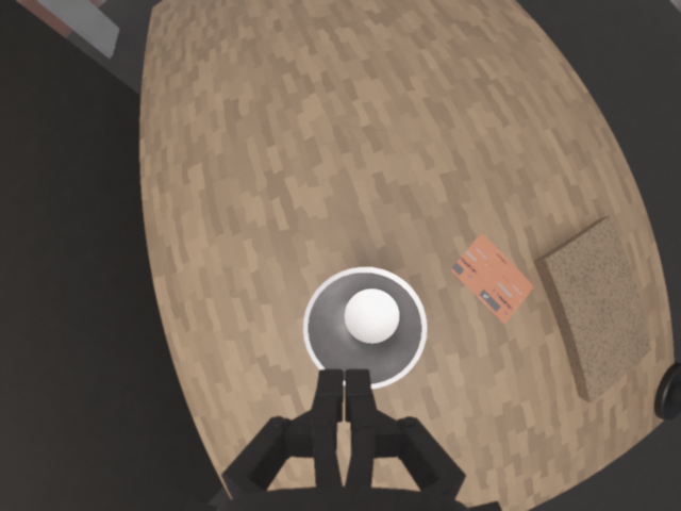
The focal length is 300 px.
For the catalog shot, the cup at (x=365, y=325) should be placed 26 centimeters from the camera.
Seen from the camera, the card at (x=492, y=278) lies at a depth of 28.8 centimeters.
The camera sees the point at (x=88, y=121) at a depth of 50.3 centimeters.
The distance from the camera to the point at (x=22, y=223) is 30.6 centimeters.
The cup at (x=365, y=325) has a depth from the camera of 30.2 centimeters.
